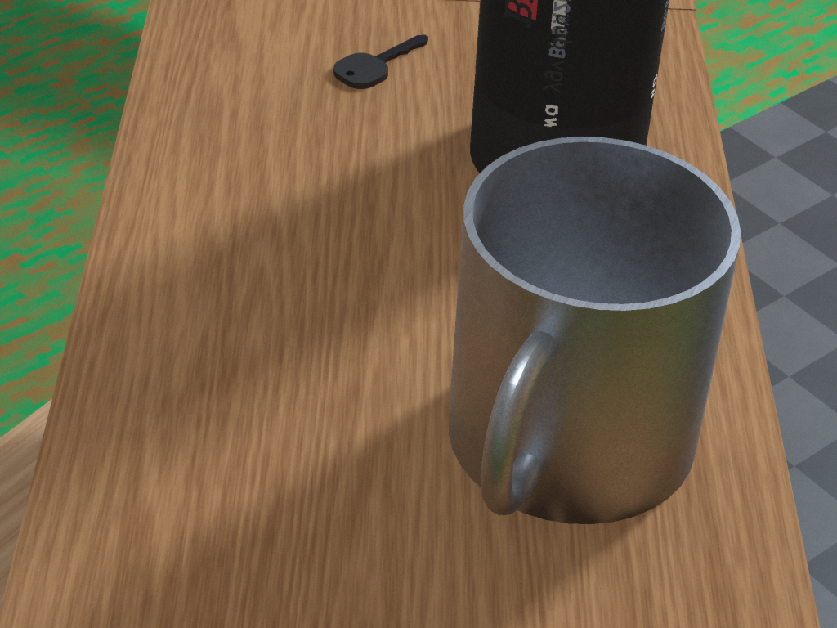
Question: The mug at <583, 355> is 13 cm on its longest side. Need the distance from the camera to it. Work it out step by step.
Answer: Physical size ≈ 13.0 cm (from the question)
Edge pixels: (580, 523), (607, 138)
Size in the image = √((607 - 580)² + (523 - 138)²) = 386 px
Focal length ≈ 1710 px
Depth = focal length × physical size / size in the image = 1710 × 13.0 / 386 = 57.6 cm
